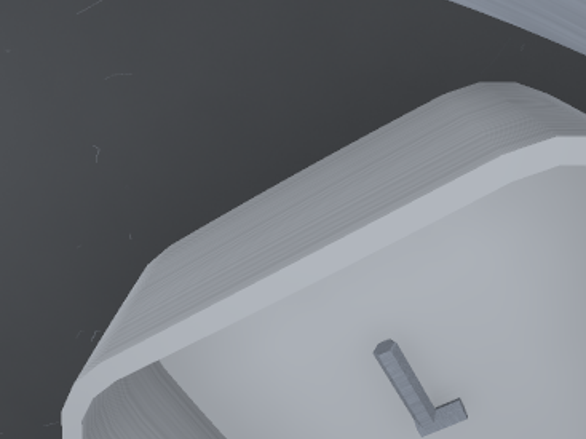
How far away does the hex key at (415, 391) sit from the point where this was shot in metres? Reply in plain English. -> Relative to the camera, the hex key at (415, 391) sits at a depth of 0.17 metres.
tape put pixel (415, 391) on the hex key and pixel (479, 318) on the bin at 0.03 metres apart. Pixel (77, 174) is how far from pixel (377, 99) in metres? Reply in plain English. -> As the crow flies, pixel (377, 99) to pixel (77, 174) is 0.09 metres.
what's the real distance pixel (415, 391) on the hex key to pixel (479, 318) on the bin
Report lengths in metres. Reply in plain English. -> From pixel (415, 391) on the hex key to pixel (479, 318) on the bin it is 0.03 metres.
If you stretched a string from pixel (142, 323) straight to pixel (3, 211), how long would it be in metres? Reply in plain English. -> The Euclidean distance from pixel (142, 323) to pixel (3, 211) measures 0.08 metres.
